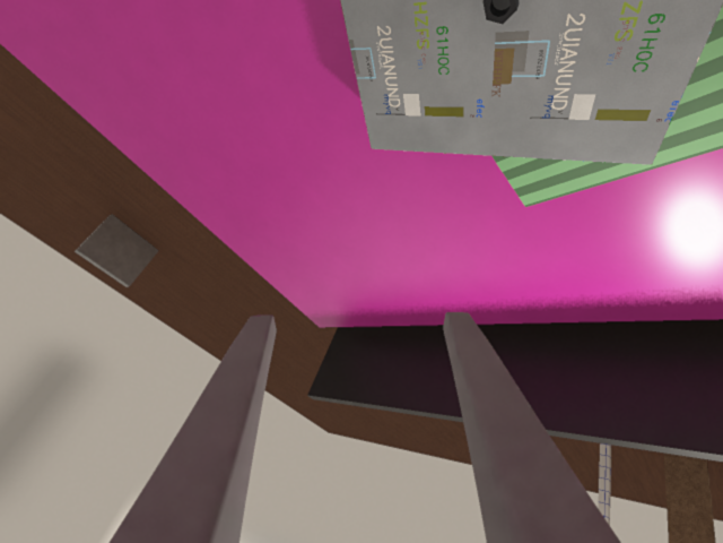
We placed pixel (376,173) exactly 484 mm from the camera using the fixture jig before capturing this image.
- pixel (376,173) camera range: 484 mm
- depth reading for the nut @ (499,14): 261 mm
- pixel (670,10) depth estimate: 235 mm
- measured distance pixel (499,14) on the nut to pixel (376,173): 239 mm
